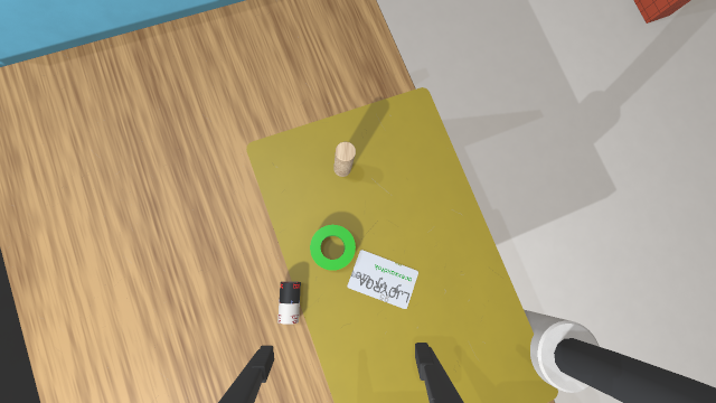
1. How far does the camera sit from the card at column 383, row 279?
Around 47 centimeters.
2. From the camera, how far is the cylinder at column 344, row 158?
About 41.3 centimeters from the camera.
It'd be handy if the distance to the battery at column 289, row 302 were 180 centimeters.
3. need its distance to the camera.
It's 42.9 centimeters away.
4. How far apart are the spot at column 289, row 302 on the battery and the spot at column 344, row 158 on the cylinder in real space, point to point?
They're about 19 centimeters apart.
